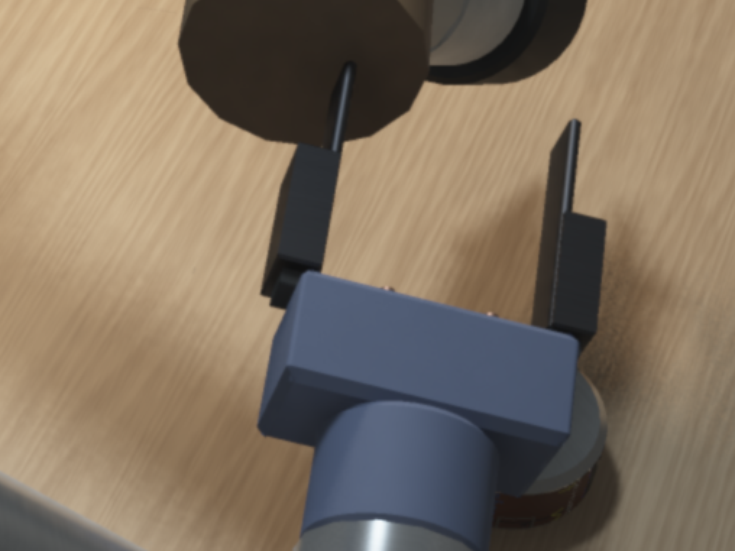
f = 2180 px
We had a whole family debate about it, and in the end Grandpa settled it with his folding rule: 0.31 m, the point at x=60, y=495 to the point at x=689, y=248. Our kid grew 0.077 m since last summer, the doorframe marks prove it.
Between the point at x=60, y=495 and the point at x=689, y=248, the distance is 0.31 m.
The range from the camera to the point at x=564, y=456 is 0.86 m.
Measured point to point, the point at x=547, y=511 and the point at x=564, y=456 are 0.023 m apart.
